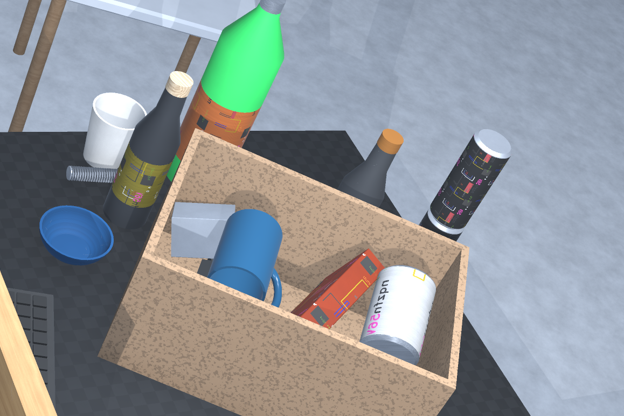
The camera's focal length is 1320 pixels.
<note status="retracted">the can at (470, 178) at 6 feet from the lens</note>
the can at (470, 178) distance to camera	5 feet
